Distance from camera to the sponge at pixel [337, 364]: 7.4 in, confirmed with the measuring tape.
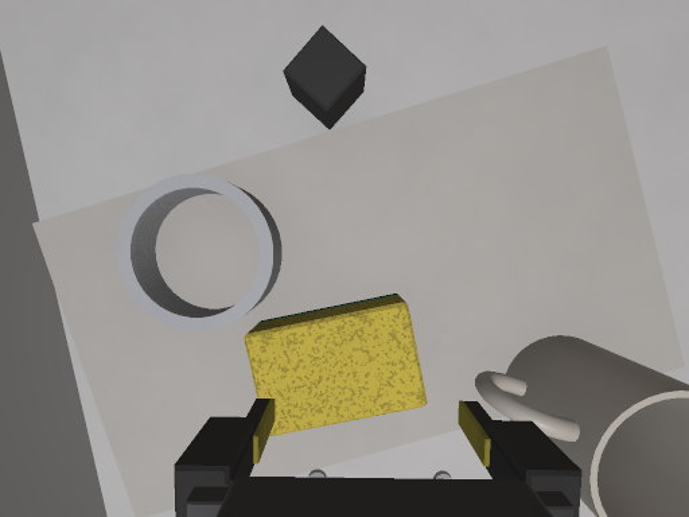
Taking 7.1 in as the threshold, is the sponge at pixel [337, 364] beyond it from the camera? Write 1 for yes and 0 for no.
1
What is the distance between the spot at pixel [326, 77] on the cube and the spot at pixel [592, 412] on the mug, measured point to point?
8.7 in.
